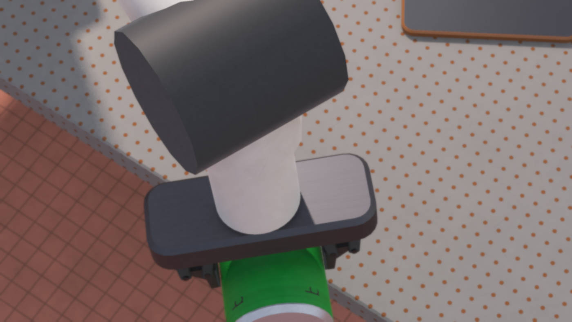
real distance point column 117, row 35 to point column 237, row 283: 0.24 m
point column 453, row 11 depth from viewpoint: 1.258 m
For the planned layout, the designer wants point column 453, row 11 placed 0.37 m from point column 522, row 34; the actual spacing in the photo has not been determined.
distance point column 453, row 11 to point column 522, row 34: 0.06 m
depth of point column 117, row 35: 0.868 m
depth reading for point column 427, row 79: 1.238 m
